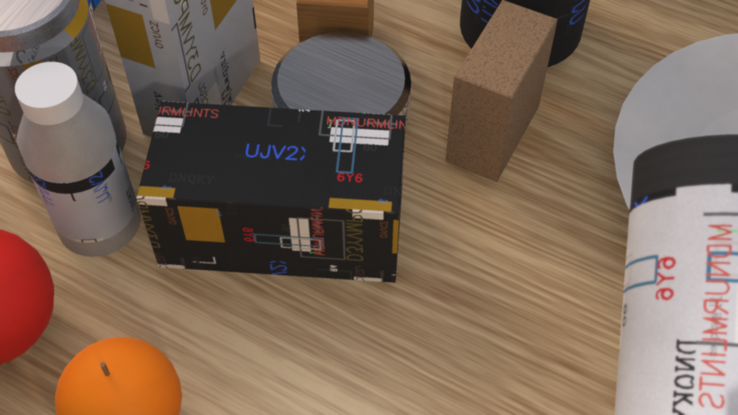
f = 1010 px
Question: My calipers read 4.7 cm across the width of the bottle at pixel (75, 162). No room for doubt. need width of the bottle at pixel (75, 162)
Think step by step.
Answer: Real span ≈ 4.7 cm (from the question)
Answer: 4.7 cm
